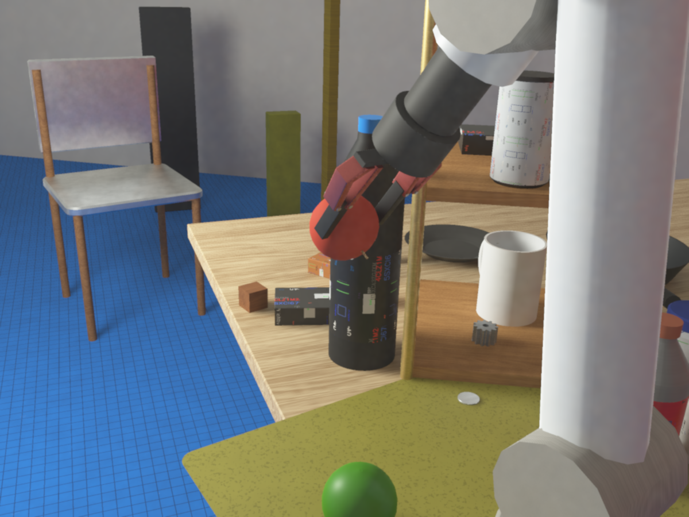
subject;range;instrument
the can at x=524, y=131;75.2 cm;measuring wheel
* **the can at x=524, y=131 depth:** 75.2 cm
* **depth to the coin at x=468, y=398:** 82 cm
